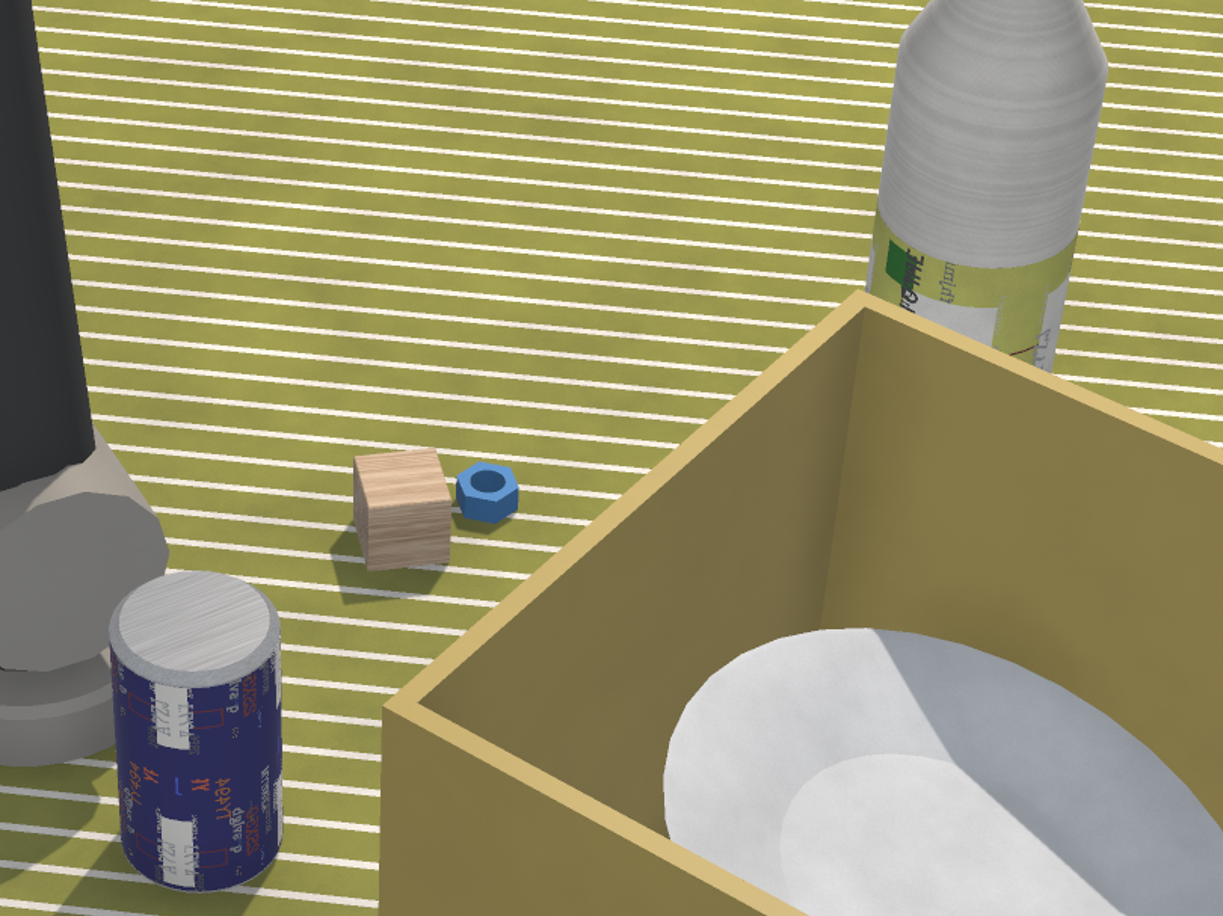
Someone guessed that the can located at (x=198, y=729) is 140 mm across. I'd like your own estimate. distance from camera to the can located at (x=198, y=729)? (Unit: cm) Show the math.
Physical size ≈ 6.4 cm
Edge pixels: (115, 733), (281, 730)
Size in pixels = √((281 - 115)² + (733 - 730)²) = 166 px
Focal length ≈ 3220 px
Distance from the camera = focal length × physical size / size in pixels = 3220 × 6.4 / 166 = 124.1 cm
